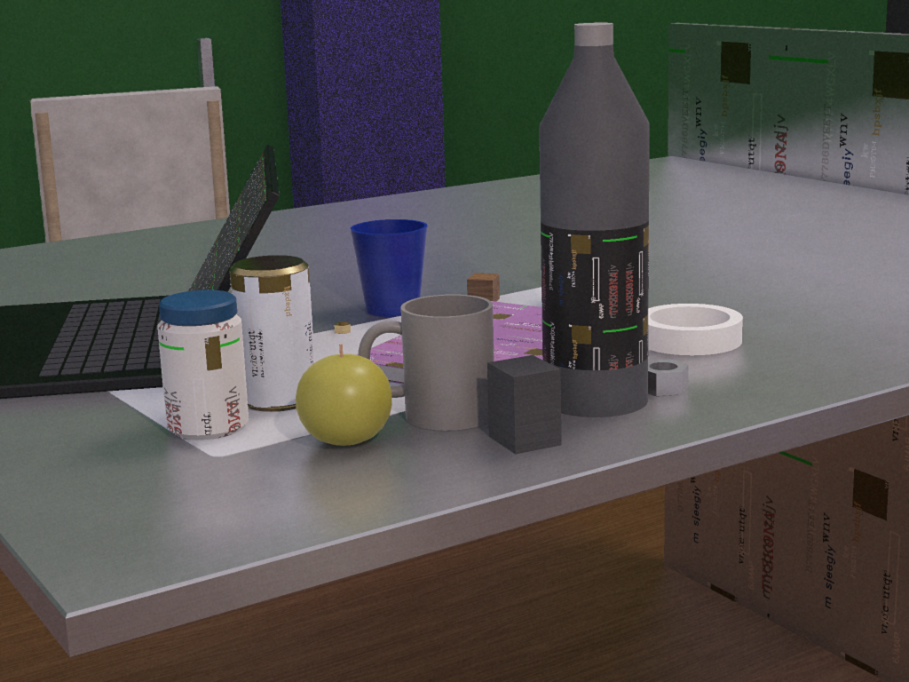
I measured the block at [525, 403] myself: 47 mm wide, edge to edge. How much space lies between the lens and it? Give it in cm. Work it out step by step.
Physical size ≈ 4.7 cm (your figure)
Edge pixels: (488, 404), (560, 404)
Size in the image = 560 - 488 = 72 px
Focal length ≈ 1420 px
Distance = focal length × physical size / size in the image = 1420 × 4.7 / 72 = 92.7 cm
